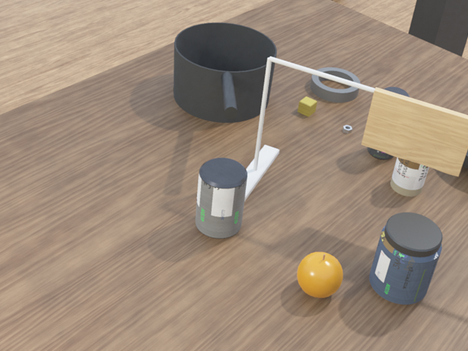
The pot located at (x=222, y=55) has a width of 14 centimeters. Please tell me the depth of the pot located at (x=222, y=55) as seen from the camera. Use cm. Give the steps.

Real size ≈ 14.0 cm (as stated)
Opposite edges: (174, 71), (265, 73)
Size in the image = √((265 − 174)² + (73 − 71)²) = 91 px
Focal length ≈ 720 px
Distance from the camera = focal length × real size ÷ size in the image = 720 × 14.0 ÷ 91 = 110.8 cm
